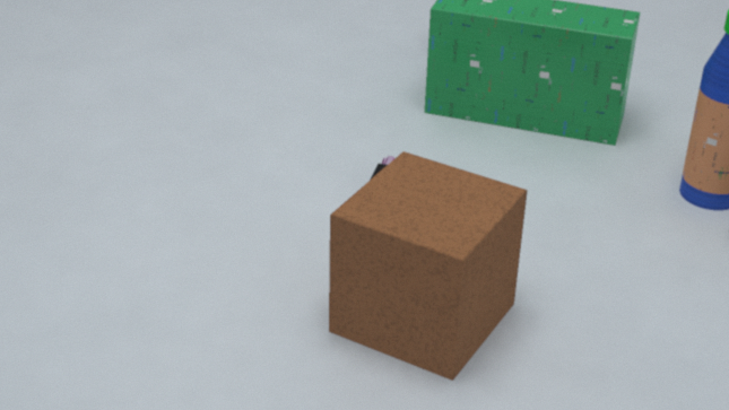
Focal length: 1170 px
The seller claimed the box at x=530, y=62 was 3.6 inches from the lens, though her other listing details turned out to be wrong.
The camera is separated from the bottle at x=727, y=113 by 33.5 inches.
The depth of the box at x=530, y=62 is 37.8 inches.
